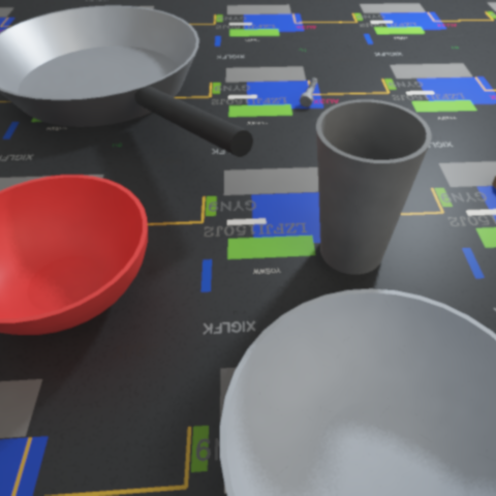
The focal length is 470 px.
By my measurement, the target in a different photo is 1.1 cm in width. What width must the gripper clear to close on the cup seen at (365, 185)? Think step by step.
Distance ≈ 31.0 cm
Edges: (317, 167), (404, 202)
Apparent size = √((404 - 317)² + (202 - 167)²) = 94 px
True size = distance · apparent size / focal length = 31.0 · 94 / 470 = 6.2 cm
